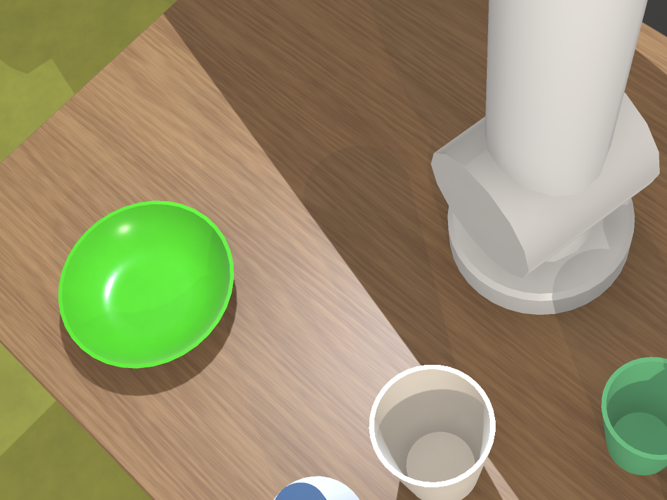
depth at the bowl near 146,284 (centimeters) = 85.6
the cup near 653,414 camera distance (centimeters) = 75.7
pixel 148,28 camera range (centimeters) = 96.7
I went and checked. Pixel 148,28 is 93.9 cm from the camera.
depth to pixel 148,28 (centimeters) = 93.9
